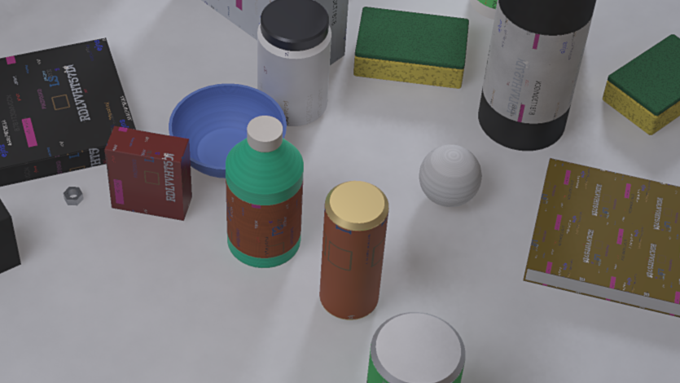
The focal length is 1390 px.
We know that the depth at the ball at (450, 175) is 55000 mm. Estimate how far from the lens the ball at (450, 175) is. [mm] 55000 mm can't be right. It looks like about 1280 mm.
